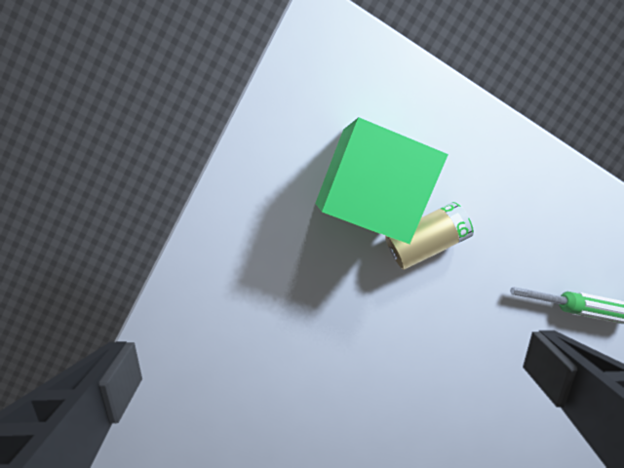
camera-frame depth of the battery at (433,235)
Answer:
I'd say 220 mm.
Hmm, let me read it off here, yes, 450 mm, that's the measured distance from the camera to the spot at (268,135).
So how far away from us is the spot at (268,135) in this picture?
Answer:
Depth: 450 mm.
